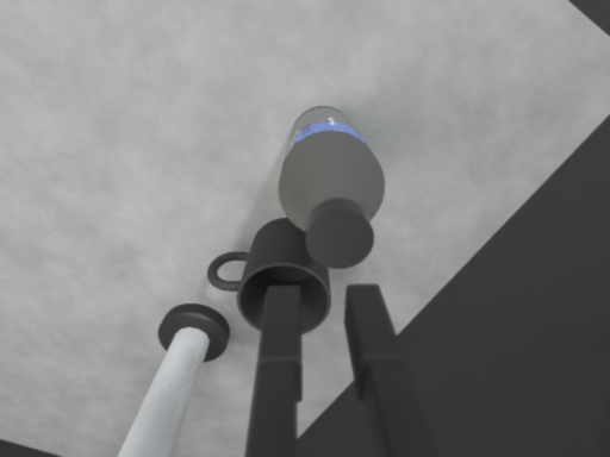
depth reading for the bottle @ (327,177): 16 cm
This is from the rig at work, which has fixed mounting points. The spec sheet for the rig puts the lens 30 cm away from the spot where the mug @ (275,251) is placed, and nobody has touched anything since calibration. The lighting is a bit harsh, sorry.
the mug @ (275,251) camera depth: 30 cm
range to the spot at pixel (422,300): 42 cm
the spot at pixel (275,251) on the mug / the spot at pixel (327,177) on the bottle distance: 15 cm
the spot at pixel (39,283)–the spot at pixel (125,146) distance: 23 cm
